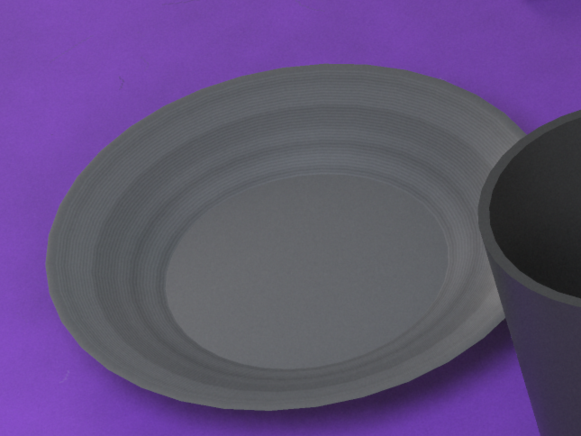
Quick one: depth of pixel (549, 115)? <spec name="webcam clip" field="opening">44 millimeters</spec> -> The distance from the camera to pixel (549, 115) is 1055 millimeters.
